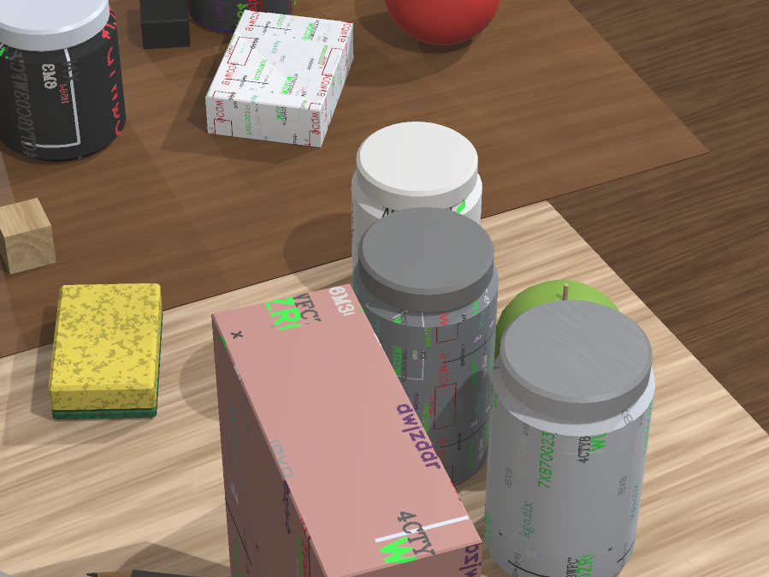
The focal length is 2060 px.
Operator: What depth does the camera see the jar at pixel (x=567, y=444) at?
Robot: 94.4 cm.
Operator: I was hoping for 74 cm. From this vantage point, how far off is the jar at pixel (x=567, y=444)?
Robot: 94.4 cm.
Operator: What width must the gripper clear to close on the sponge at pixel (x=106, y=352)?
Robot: 5.8 cm.
